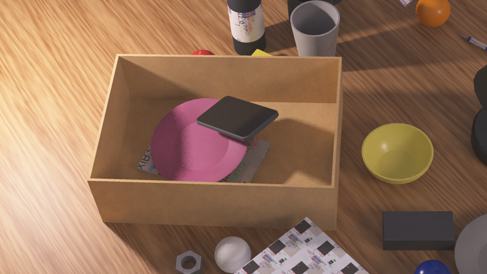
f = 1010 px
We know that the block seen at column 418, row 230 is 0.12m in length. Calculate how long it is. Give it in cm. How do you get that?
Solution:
Physical span ≈ 12.0 cm, as given
Answer: 12.0 cm
